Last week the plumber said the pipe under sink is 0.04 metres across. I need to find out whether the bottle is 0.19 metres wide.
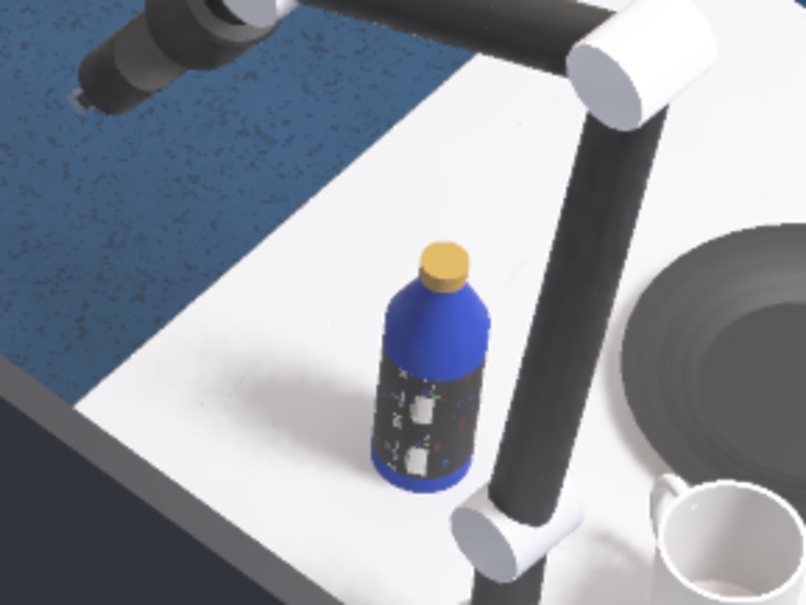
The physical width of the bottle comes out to 0.06 metres.
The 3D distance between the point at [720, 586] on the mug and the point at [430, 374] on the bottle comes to 0.23 metres.
